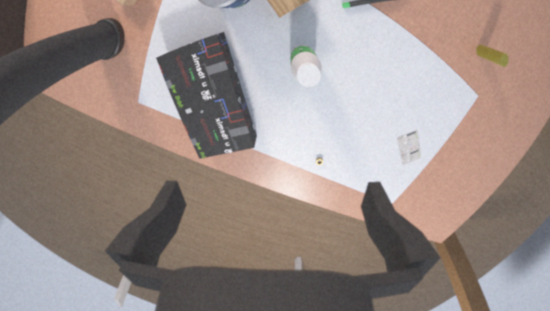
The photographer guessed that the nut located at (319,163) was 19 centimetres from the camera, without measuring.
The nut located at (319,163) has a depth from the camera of 53 centimetres.
